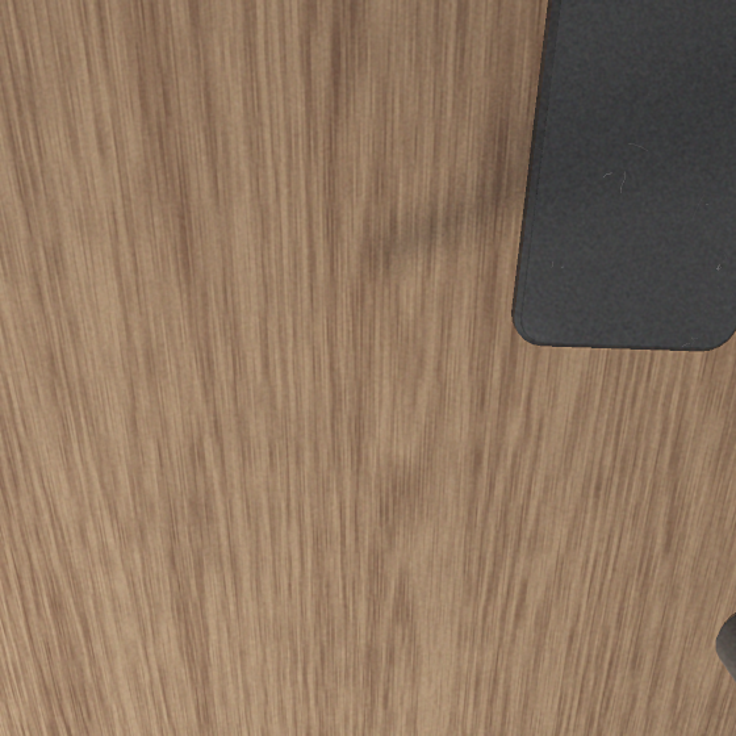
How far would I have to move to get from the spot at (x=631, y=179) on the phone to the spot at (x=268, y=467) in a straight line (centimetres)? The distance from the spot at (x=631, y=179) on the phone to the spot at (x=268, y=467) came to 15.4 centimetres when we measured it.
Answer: 15.4 centimetres
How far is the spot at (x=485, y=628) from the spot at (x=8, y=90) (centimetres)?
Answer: 25.6 centimetres
